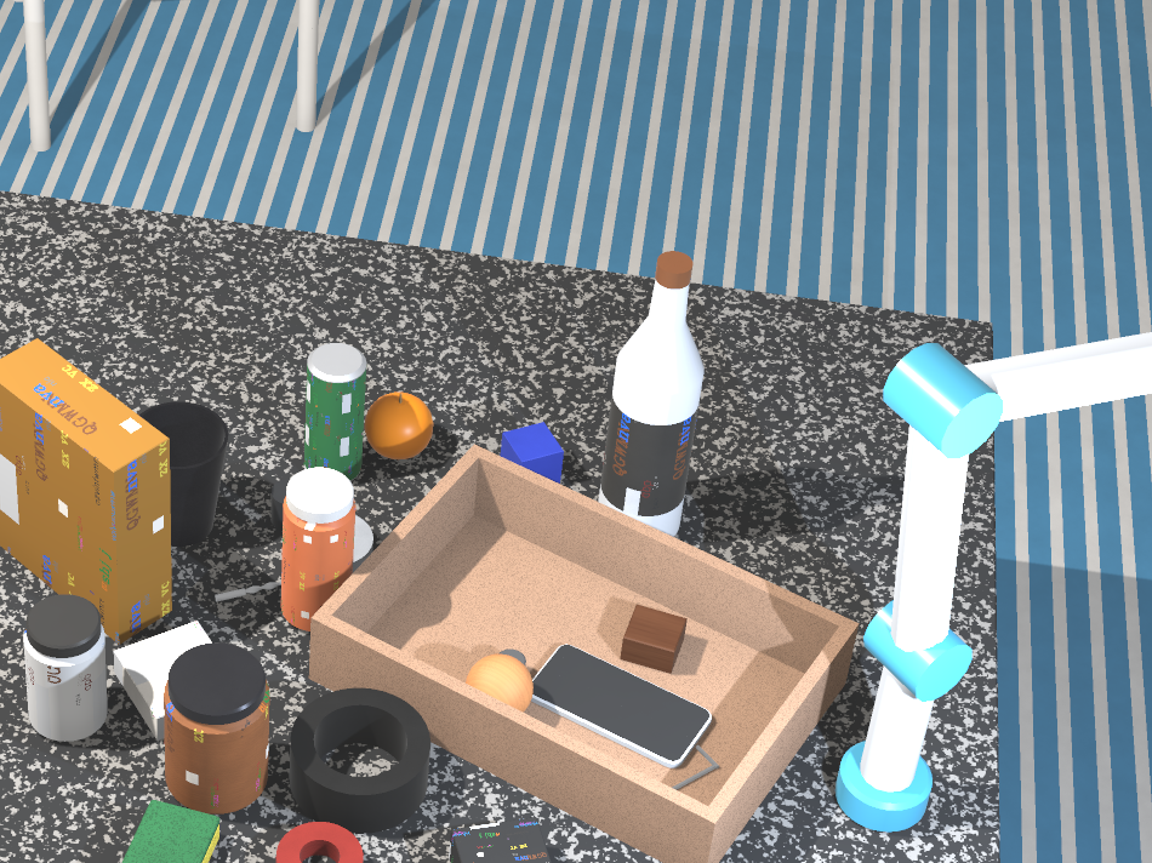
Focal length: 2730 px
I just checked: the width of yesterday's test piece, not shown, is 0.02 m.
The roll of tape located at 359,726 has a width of 0.11 m.
